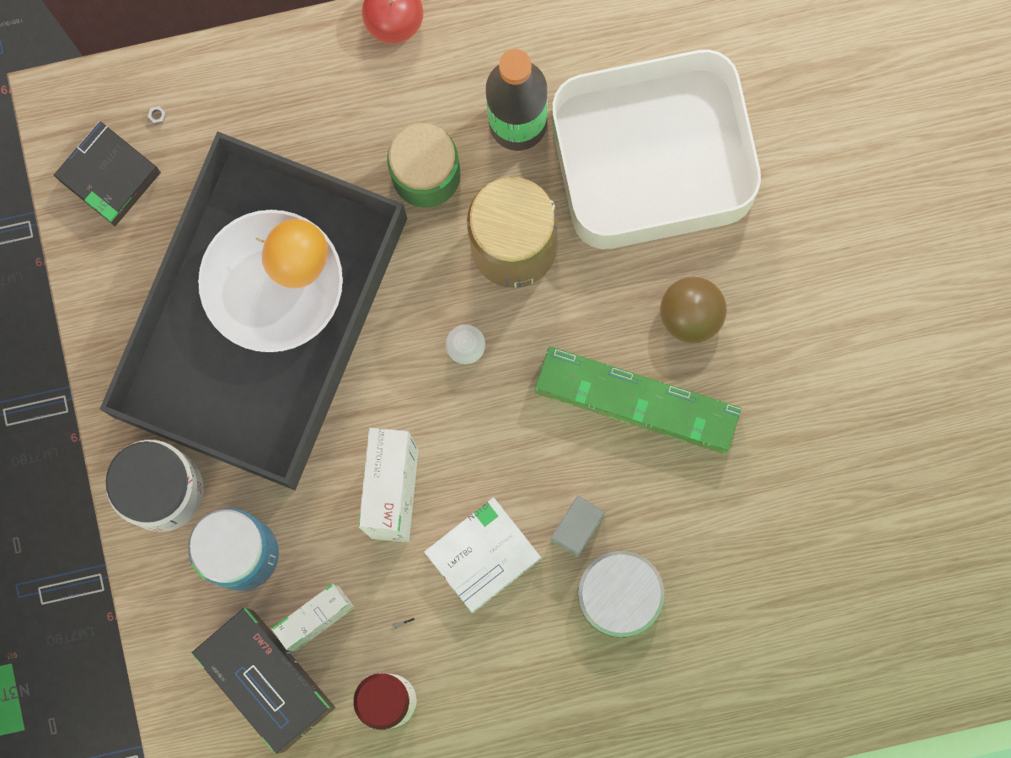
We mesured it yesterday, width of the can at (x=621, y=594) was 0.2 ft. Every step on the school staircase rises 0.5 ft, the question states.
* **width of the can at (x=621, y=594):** 0.2 ft.
